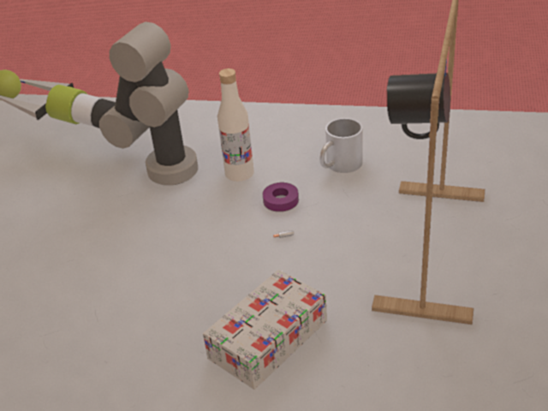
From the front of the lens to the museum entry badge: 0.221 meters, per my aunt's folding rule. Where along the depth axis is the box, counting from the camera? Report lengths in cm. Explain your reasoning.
Actual size ≈ 11.2 cm
Opposite edges: (242, 300), (291, 353)
Apparent size = √((291 - 242)² + (353 - 300)²) = 72 px
Focal length ≈ 790 px
Depth = focal length · actual size / apparent size = 790 · 11.2 / 72 = 122.9 cm
